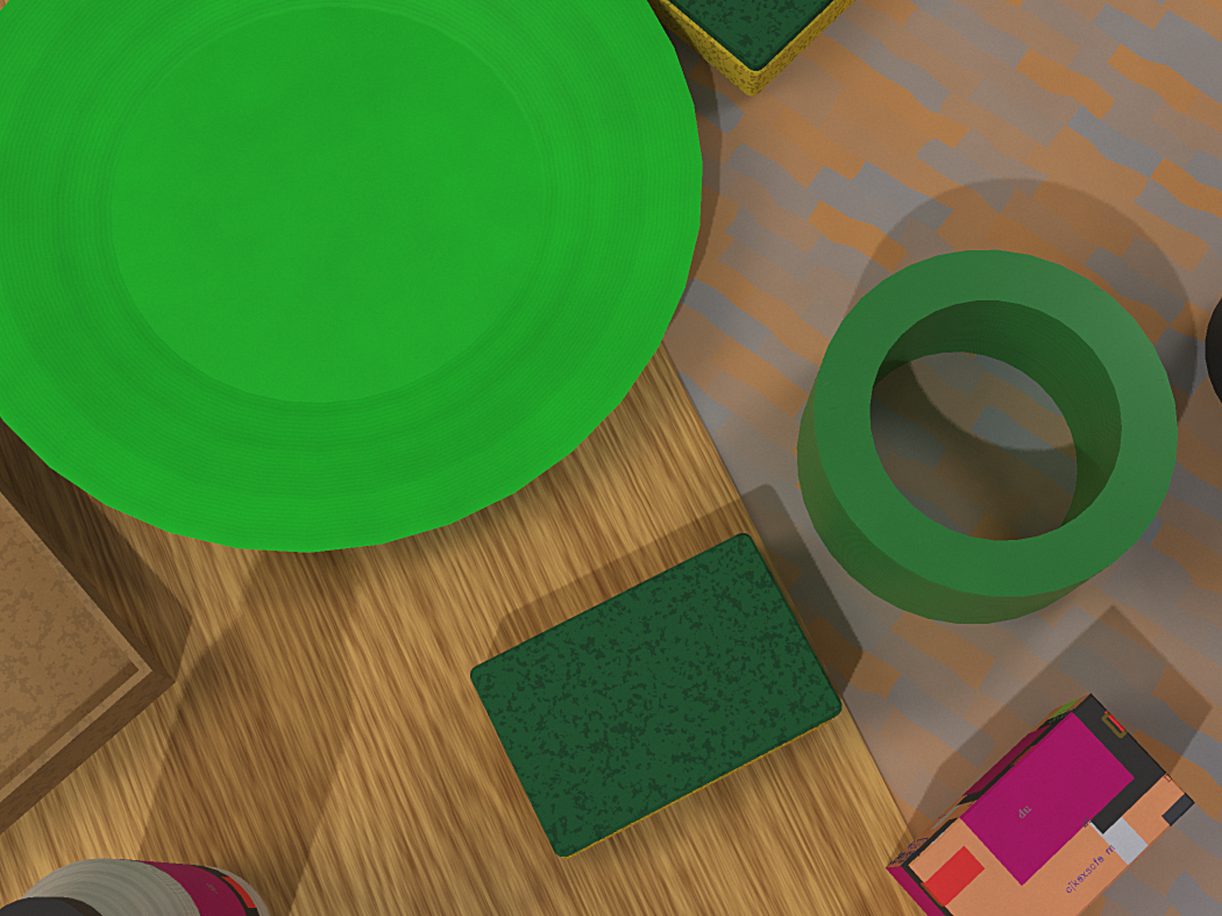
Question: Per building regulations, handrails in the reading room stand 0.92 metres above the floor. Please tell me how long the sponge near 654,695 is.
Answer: about 0.1 metres

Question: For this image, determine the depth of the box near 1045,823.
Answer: about 0.45 metres

